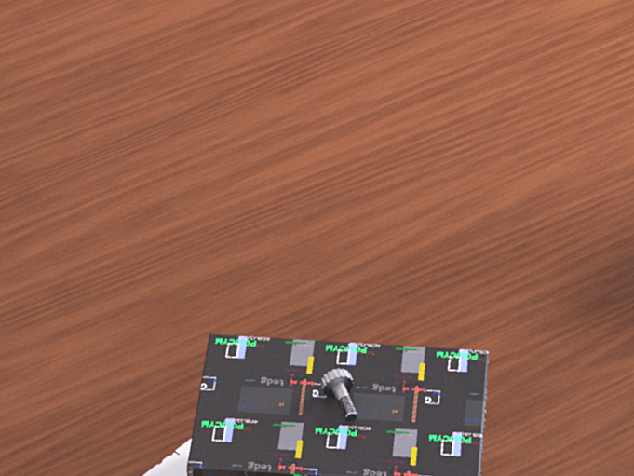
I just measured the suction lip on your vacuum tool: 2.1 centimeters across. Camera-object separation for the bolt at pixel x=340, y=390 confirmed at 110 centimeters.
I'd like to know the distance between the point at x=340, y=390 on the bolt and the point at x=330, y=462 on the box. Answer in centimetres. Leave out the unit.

3

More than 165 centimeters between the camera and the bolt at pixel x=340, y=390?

No.

